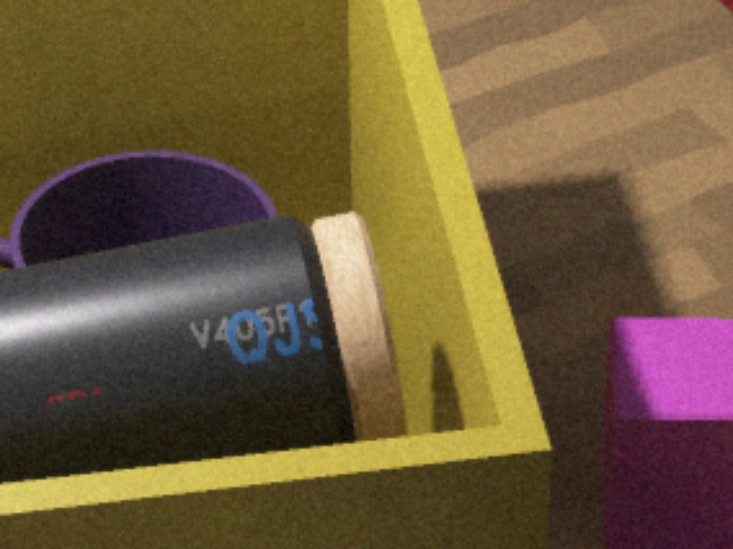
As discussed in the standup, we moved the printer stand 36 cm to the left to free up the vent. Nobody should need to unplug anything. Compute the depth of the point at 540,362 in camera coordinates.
103.5 cm

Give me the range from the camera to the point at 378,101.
95 cm

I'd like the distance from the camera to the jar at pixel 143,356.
80.2 cm

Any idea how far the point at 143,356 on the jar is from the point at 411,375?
15.9 cm

